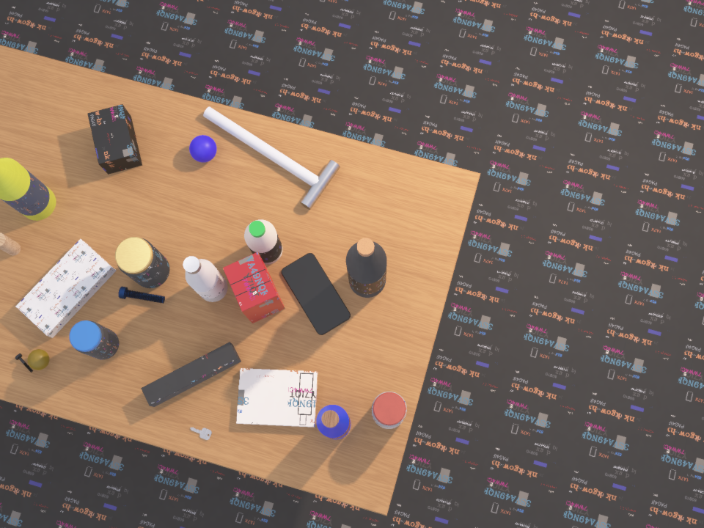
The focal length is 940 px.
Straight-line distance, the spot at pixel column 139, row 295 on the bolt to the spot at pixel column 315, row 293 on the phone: 0.36 metres.
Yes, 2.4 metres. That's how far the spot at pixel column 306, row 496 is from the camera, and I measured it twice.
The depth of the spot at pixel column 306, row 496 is 2.4 metres.
